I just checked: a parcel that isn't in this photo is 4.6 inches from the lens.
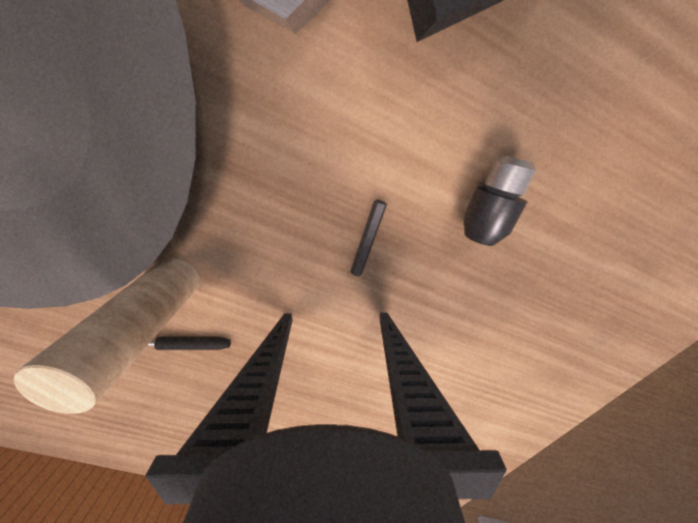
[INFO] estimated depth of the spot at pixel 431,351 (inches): 7
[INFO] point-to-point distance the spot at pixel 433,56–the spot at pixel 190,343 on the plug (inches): 7
